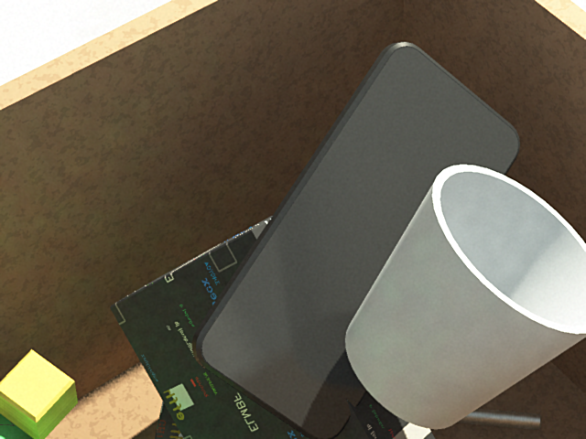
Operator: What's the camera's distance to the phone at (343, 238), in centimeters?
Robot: 59
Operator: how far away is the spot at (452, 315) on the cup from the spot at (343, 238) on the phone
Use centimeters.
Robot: 8.3
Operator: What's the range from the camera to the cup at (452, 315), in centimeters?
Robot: 52
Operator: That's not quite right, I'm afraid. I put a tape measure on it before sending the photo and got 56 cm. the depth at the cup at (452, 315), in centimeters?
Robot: 56
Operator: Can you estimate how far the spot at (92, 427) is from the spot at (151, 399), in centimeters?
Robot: 3.6
